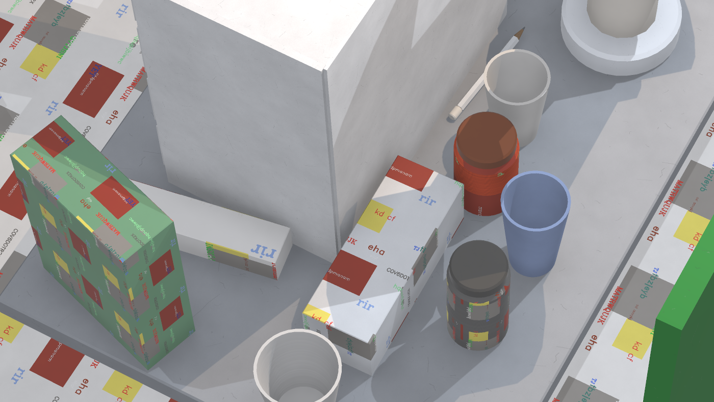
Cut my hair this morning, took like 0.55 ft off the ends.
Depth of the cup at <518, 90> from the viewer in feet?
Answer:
8.1 ft
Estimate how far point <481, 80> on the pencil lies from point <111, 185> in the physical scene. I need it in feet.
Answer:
1.5 ft
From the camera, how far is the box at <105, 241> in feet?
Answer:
7.2 ft
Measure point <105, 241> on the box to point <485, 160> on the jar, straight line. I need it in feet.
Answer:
1.3 ft
